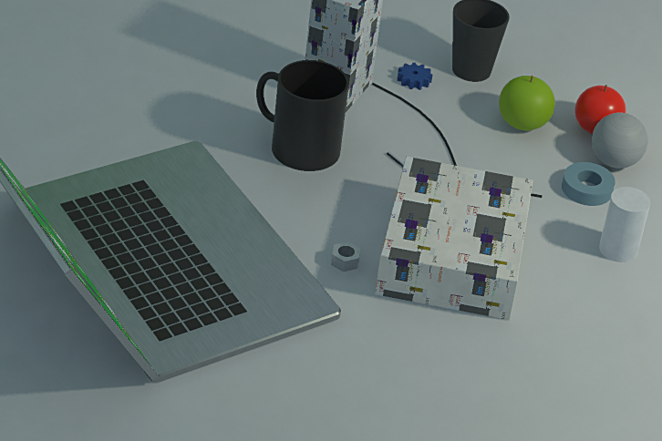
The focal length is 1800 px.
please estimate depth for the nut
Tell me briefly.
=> 2.14 metres from the camera.
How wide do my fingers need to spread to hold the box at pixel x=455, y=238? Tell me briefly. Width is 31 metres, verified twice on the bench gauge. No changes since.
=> It looks closer to 0.16 metres, so I'd double-check that 31 metres.
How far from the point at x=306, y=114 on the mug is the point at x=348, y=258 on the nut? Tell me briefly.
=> It comes to 0.21 metres.
